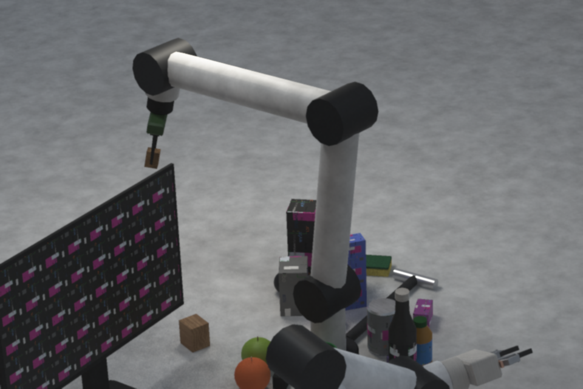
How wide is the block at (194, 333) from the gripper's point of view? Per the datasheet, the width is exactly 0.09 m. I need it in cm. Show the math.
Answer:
True size = 9.0 cm (given)
Answer: 9.0 cm
